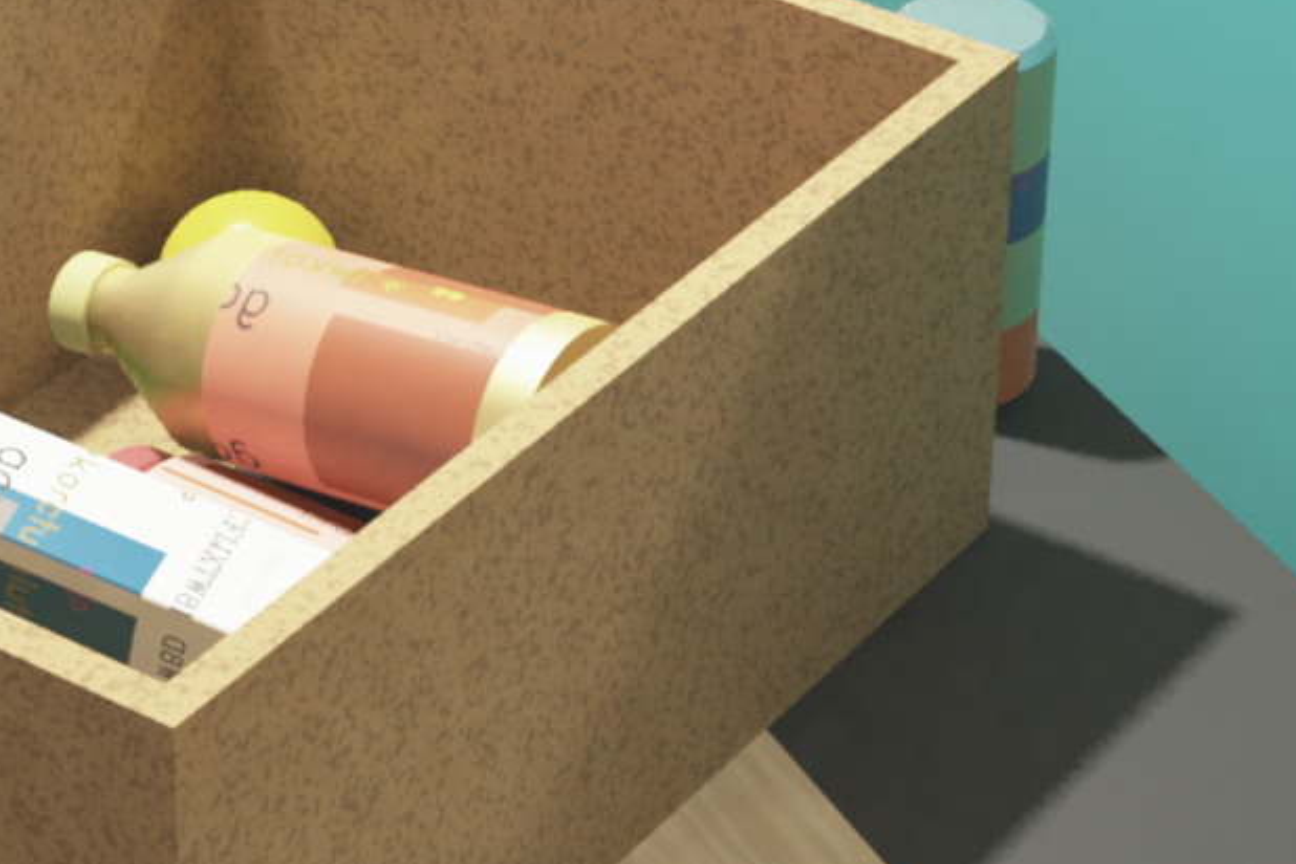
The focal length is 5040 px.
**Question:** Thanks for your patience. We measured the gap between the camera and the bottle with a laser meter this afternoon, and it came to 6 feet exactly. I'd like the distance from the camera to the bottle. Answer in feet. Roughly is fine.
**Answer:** Relative to the camera, the bottle sits at a depth of 6 feet.

